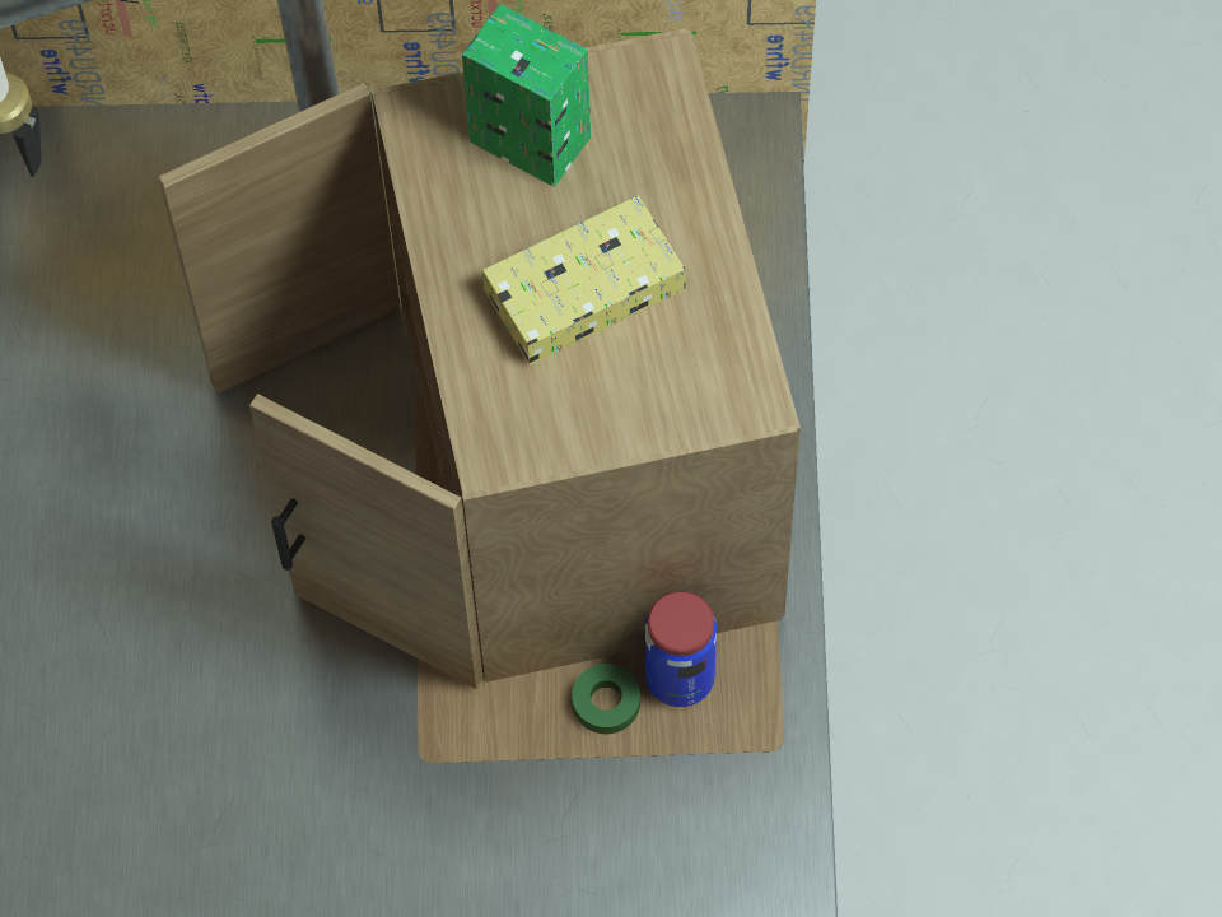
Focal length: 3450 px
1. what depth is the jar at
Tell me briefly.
Estimated at 3.34 meters.
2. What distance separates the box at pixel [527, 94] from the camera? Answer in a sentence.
I'd say 3.1 meters.
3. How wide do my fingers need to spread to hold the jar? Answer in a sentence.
It's about 0.07 meters across.
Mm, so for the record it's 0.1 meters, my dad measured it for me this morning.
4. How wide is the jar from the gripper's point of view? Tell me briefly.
0.1 meters
